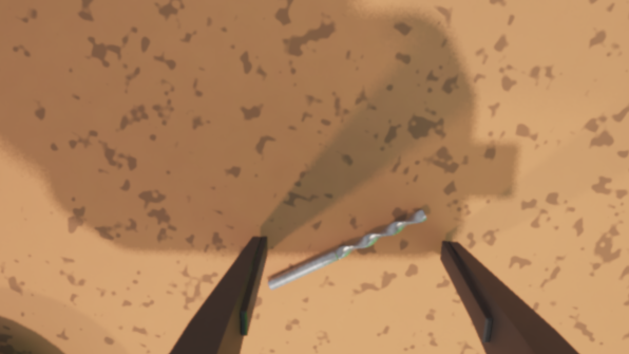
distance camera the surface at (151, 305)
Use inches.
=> 5.5 inches
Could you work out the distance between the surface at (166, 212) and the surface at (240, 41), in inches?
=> 2 inches
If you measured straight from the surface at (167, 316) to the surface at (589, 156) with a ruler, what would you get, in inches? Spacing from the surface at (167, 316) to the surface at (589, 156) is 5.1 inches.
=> 5.1 inches
